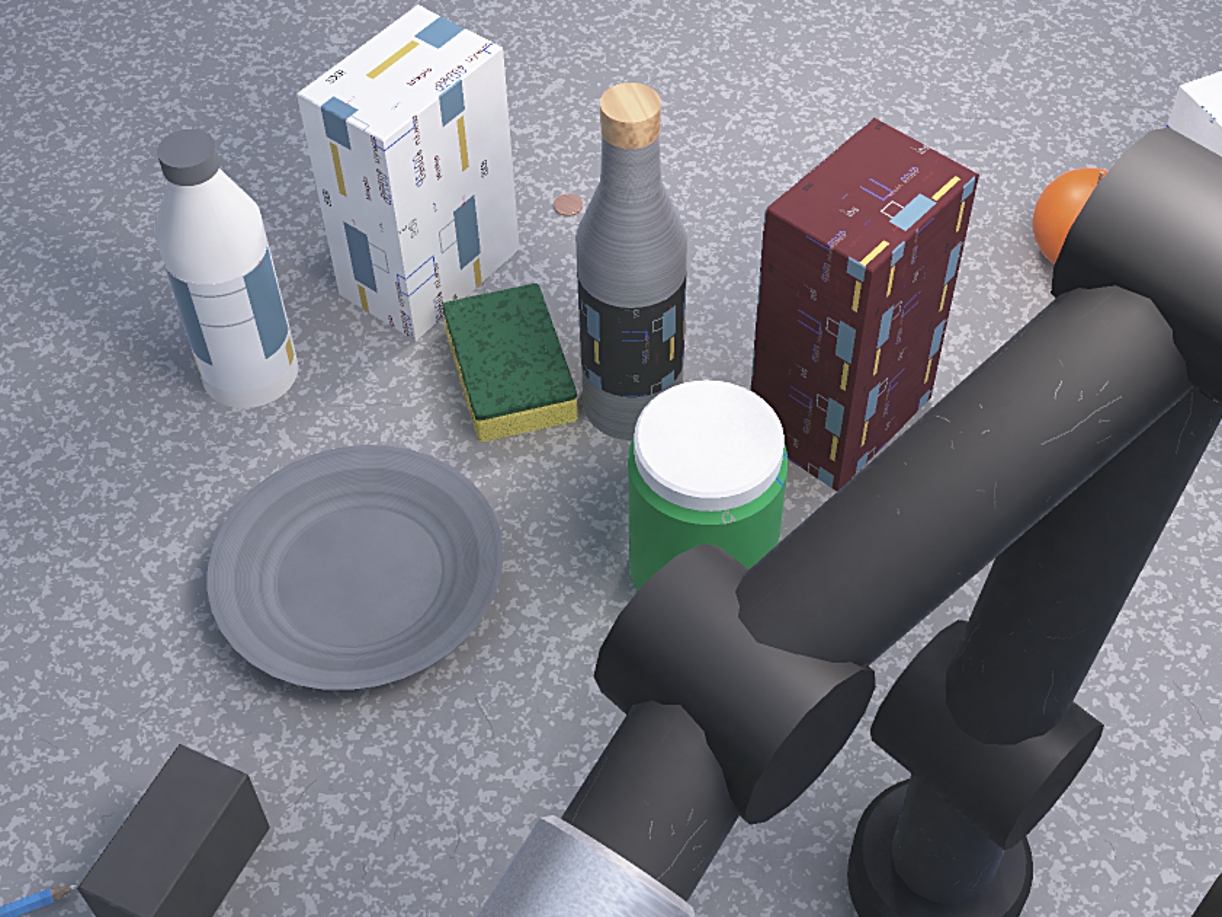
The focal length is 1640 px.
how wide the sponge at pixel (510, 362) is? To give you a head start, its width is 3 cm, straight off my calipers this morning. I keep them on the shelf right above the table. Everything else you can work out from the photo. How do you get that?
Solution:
Real span = 3.0 cm (as stated)
There's nothing to calculate: the width is 3.0 cm.
